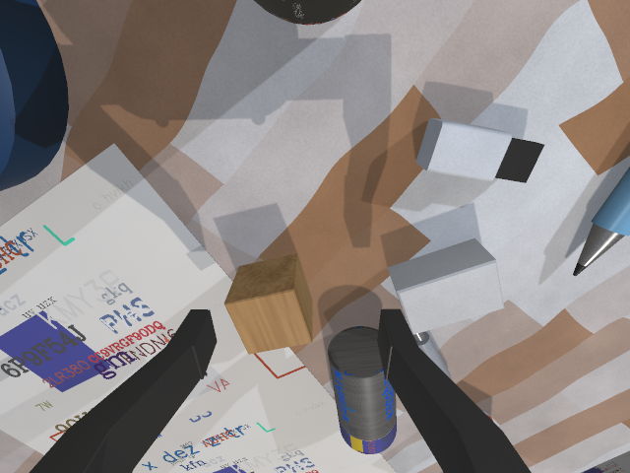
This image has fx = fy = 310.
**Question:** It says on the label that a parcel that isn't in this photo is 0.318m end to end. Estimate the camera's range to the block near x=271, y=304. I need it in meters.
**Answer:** The block near x=271, y=304 sits about 0.126m away.

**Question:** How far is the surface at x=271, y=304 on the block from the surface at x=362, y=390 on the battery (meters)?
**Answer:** 0.062m or so.

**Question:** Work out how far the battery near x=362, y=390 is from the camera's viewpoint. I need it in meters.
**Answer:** Depth: 0.144m.

